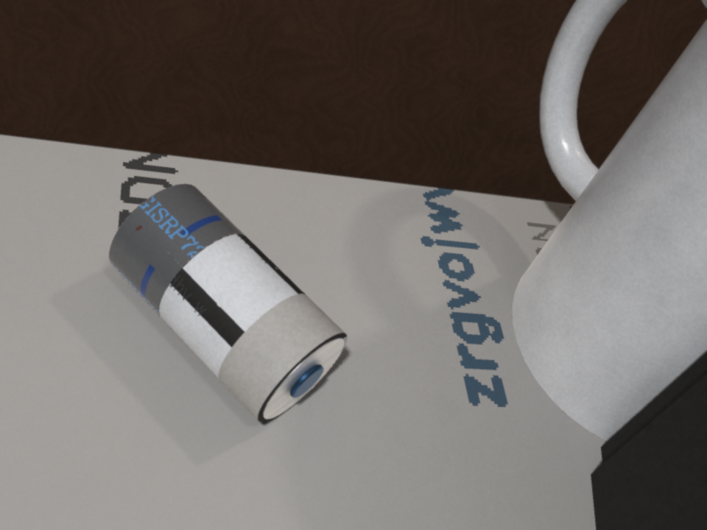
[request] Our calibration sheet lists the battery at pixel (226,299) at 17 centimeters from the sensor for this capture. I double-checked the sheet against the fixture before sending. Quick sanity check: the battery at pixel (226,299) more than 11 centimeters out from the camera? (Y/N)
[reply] Y.
